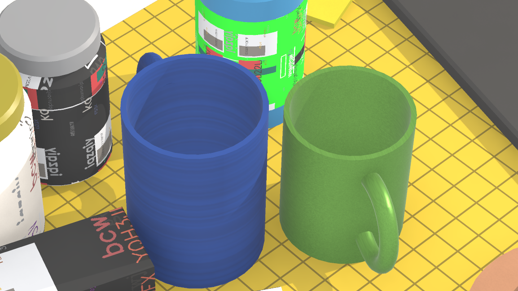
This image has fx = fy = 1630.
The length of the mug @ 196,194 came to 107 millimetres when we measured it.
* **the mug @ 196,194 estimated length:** 107 millimetres
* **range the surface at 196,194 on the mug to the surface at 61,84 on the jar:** 86 millimetres
